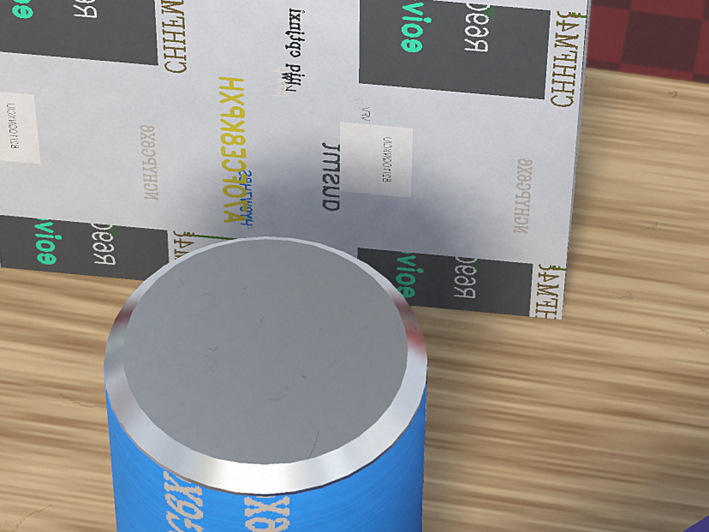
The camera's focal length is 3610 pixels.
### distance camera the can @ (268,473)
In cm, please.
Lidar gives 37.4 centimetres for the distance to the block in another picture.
About 71.5 cm

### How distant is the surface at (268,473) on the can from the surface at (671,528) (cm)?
About 17 cm

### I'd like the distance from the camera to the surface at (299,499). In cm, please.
About 71.9 cm

